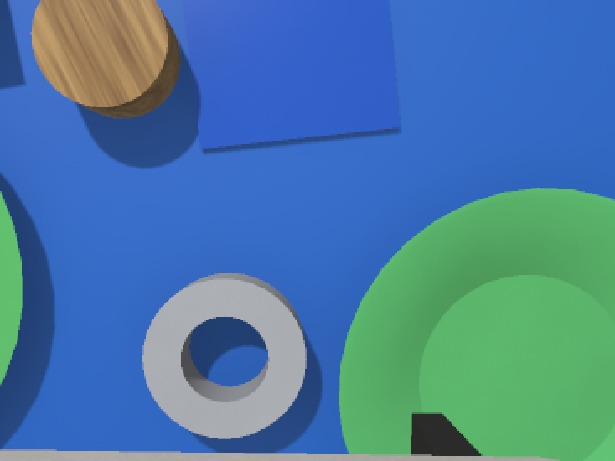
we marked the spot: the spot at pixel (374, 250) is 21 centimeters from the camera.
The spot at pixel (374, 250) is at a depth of 21 centimeters.
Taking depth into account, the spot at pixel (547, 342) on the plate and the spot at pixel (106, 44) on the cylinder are 18.5 centimeters apart.
